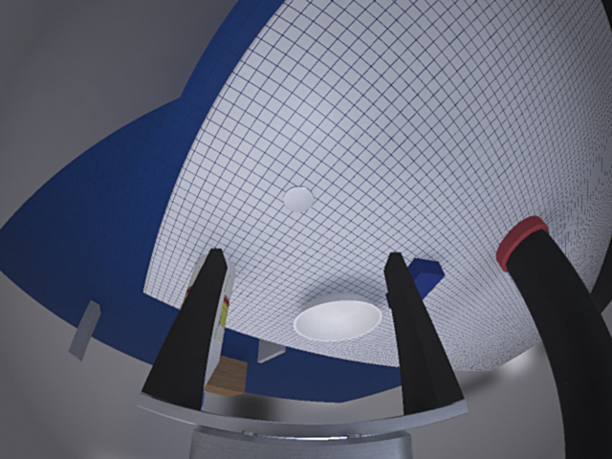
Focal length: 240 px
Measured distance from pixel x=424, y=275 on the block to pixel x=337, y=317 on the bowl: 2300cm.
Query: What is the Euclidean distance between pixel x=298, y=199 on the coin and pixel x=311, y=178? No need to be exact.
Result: 2cm.
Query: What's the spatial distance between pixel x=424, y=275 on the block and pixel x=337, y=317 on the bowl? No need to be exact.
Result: Roughly 14cm. The 2300cm figure must have the wrong number or unit.
